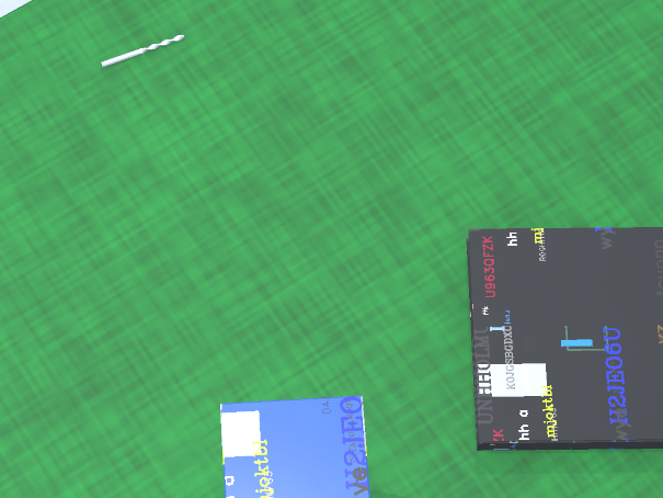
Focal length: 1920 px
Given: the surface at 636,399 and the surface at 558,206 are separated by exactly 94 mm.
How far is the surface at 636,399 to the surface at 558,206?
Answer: 94 mm.
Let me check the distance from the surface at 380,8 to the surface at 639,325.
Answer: 186 mm.
